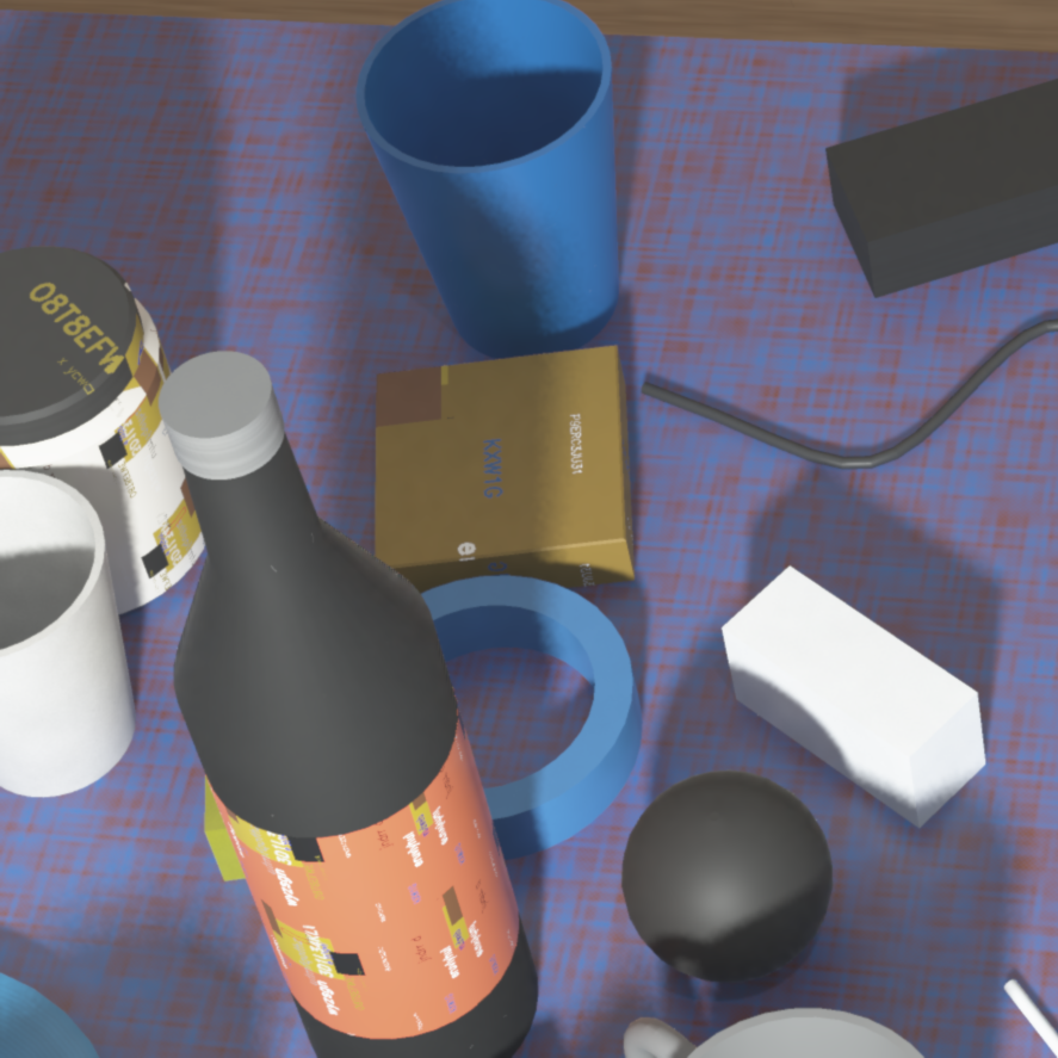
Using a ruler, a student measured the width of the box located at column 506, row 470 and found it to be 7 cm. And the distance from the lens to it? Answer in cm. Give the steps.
Real size = 7.0 cm (your figure)
Edges: (376, 476), (628, 464)
Size in pixels = sqrt((628 - 376)**2 + (476 - 464)**2) = 252 px
Focal length ~ 3860 px
Distance from the camera = focal length * real size / size in pixels = 3860 * 7.0 / 252 = 107.2 cm
